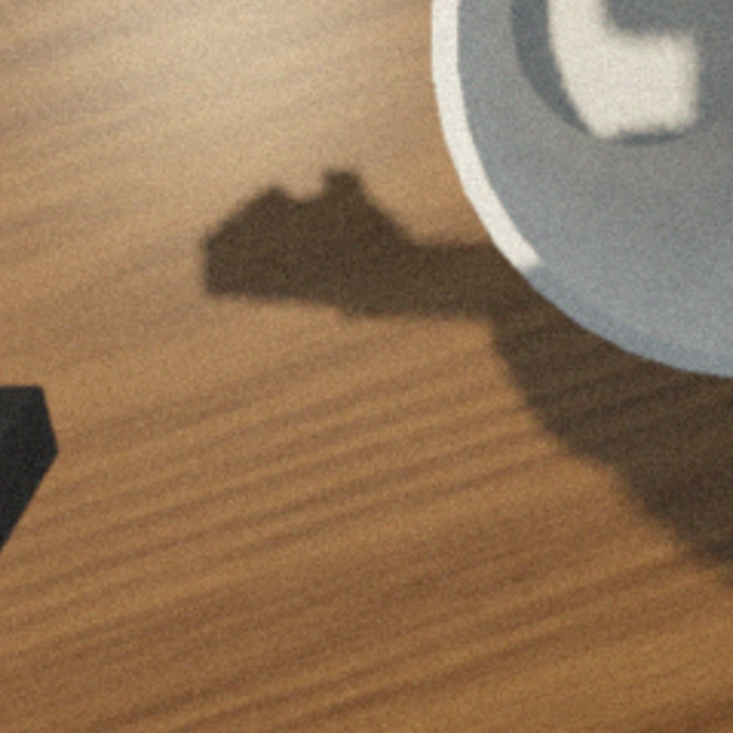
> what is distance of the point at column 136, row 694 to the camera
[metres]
Roughly 0.279 meters from the viewpoint.
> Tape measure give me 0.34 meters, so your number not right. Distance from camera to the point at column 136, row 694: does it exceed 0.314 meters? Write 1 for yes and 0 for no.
1
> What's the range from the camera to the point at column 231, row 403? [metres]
That's 0.304 meters.
